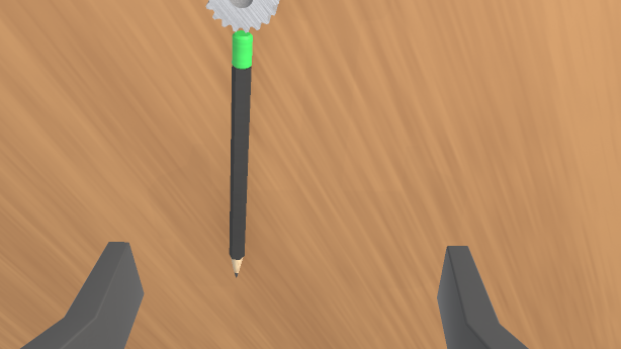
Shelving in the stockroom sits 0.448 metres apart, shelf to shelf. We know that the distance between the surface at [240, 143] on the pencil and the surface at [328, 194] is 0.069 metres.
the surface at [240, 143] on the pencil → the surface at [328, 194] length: 0.069 metres
